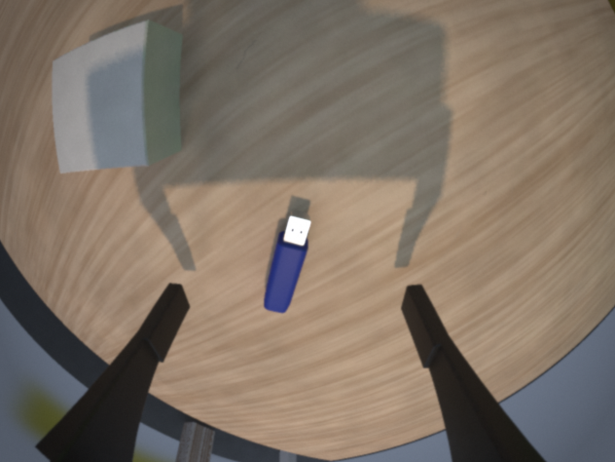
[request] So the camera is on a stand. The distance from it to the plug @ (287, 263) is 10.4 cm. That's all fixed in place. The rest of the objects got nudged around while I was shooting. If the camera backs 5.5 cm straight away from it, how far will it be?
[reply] That would be 15.9 cm.
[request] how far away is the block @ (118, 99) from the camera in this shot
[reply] The camera sees the block @ (118, 99) at a depth of 5.8 cm.
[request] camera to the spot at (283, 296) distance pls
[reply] The range from the camera to the spot at (283, 296) is 11.3 cm.
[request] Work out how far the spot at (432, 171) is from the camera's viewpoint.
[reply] Seen from the camera, the spot at (432, 171) lies at a depth of 9.7 cm.
